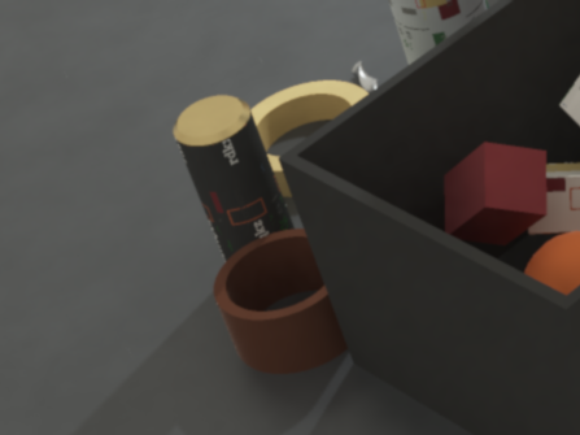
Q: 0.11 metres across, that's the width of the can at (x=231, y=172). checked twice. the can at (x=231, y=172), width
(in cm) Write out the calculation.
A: Physical size = 11.0 cm (your figure)
There's nothing to calculate: the width is 11.0 cm.
